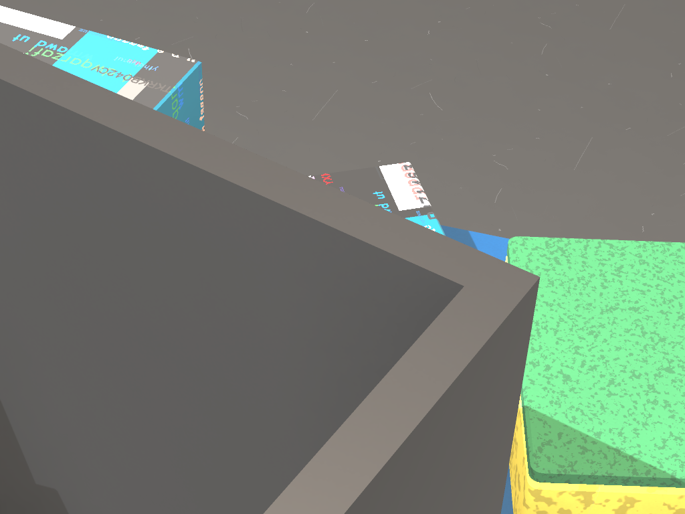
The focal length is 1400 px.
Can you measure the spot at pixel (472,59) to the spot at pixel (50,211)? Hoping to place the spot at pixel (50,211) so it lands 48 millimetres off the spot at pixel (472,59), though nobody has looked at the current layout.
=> ~1695 millimetres
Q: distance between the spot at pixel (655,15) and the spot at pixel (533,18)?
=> Around 183 millimetres, point to point.
